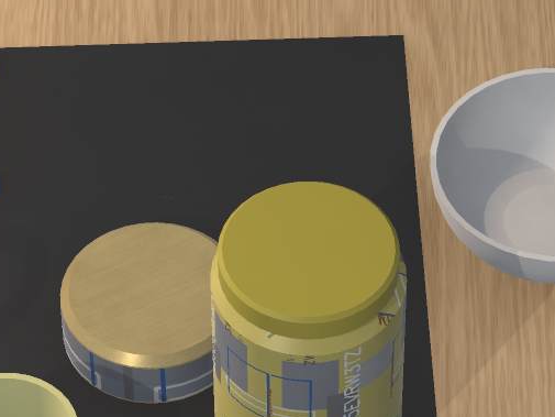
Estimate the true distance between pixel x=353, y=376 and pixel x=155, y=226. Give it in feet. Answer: 0.5
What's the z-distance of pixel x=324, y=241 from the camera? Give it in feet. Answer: 4.7
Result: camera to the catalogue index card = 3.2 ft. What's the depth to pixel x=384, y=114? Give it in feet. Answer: 5.4
